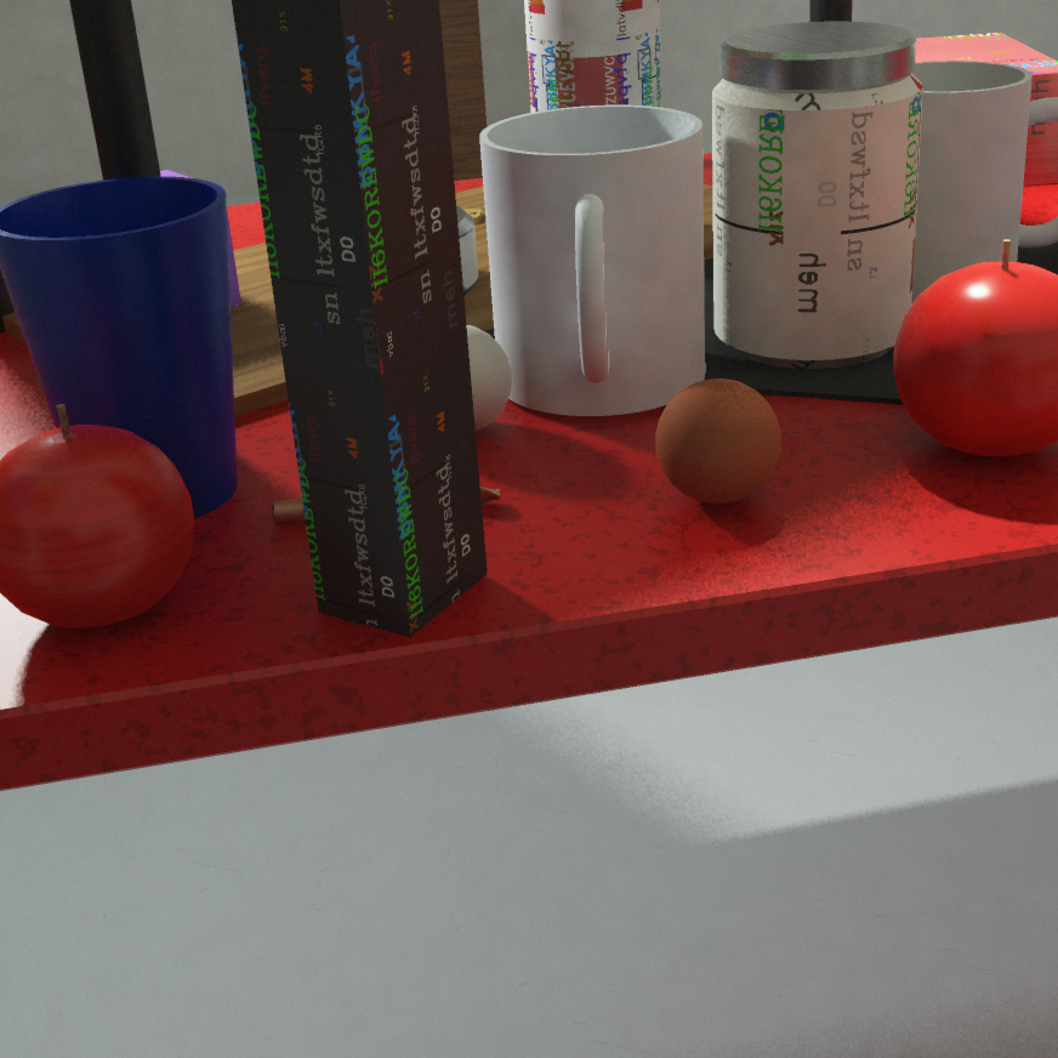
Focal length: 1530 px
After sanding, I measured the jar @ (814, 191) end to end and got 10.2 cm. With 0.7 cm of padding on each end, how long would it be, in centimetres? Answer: 11.6 cm.
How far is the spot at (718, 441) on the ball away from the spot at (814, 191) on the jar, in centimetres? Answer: 10.4 cm.
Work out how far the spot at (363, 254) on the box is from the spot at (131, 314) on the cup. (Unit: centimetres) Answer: 9 cm.
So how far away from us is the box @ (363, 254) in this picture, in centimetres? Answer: 29.8 cm.
